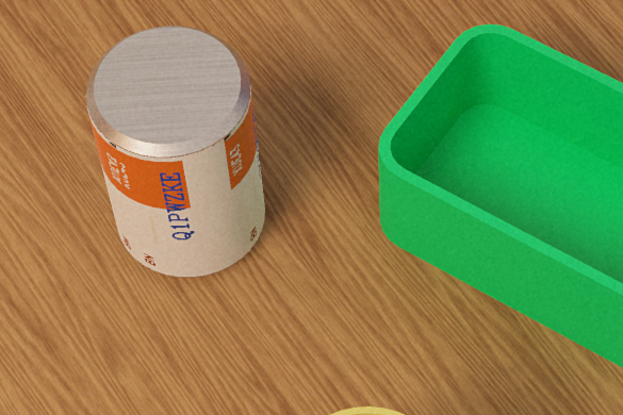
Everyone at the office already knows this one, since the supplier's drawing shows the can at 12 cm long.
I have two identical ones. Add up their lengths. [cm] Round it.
24
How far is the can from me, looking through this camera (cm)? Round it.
75
